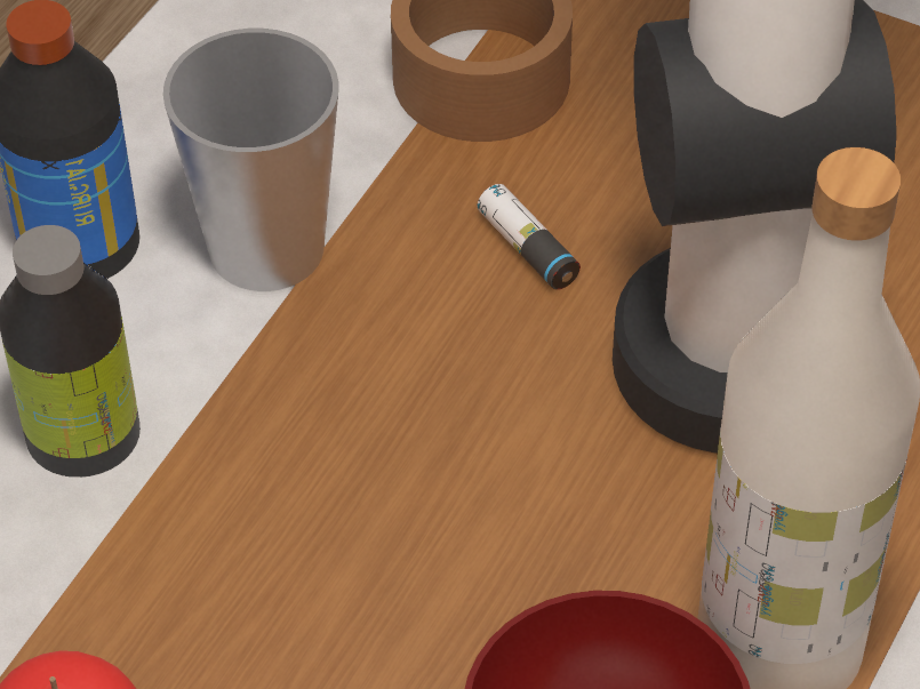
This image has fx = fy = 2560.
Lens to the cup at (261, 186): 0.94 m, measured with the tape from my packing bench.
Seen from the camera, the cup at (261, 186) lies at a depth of 0.94 m.
